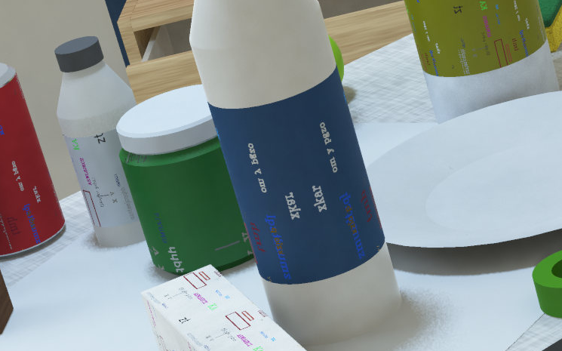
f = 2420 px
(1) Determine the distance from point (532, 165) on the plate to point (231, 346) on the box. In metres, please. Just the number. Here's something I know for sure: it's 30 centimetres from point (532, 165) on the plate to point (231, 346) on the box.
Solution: 0.3
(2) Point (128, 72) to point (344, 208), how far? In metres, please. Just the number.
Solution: 1.51
